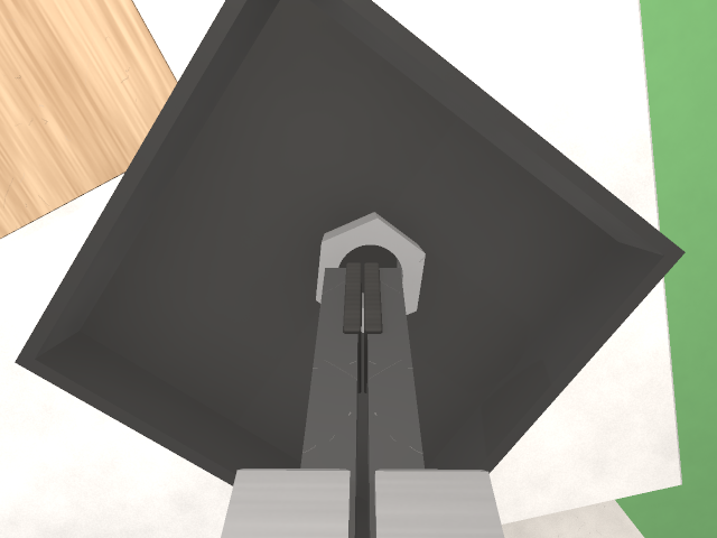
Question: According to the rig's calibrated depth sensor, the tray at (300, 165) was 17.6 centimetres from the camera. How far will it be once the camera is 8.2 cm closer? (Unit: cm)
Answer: 9.4 cm.

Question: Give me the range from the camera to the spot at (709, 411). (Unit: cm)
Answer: 106.7 cm.

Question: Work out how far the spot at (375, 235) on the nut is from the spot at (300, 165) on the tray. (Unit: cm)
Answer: 4.3 cm.

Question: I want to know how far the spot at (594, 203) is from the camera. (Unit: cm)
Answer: 15.7 cm.

